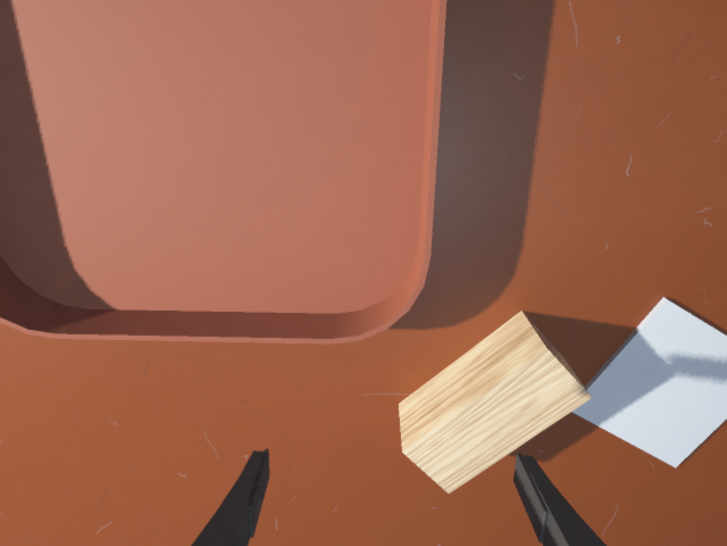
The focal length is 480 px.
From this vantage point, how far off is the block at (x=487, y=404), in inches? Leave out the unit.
8.2
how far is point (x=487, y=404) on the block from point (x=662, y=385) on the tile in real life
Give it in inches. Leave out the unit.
4
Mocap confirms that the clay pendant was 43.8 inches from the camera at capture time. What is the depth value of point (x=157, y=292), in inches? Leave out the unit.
9
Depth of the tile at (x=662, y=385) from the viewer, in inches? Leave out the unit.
9.5
